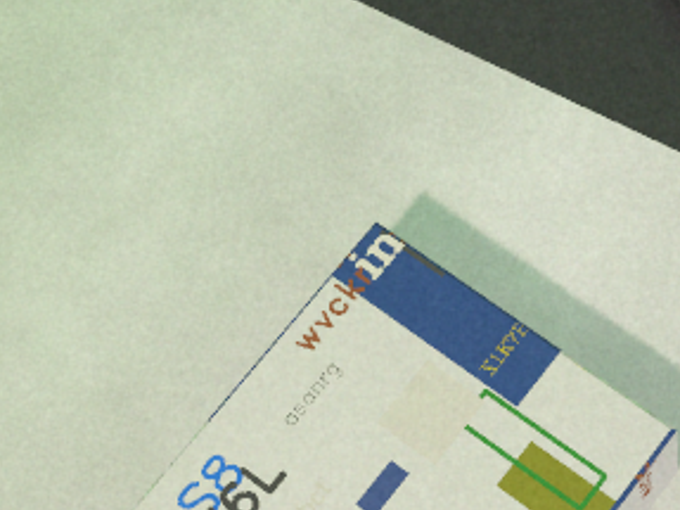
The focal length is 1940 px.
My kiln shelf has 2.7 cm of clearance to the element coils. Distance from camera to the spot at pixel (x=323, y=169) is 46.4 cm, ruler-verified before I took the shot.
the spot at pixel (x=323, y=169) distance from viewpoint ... 46.4 cm
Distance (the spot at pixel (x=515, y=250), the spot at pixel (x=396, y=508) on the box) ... 7.9 cm
